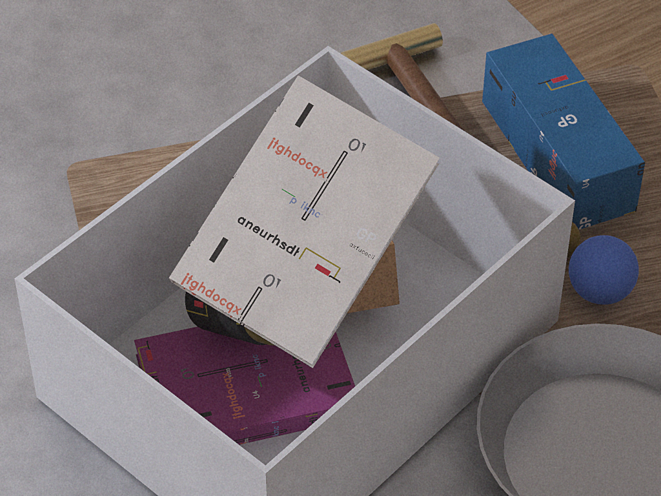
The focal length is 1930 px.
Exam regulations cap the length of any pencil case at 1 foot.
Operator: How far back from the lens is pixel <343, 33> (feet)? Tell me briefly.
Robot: Pixel <343, 33> has a depth from the camera of 7 feet.
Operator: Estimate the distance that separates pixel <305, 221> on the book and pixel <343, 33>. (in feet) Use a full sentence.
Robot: The Euclidean distance from pixel <305, 221> on the book to pixel <343, 33> measures 1.6 feet.
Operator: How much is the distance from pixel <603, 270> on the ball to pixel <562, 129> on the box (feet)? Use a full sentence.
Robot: A string stretched from pixel <603, 270> on the ball to pixel <562, 129> on the box would measure 0.6 feet.
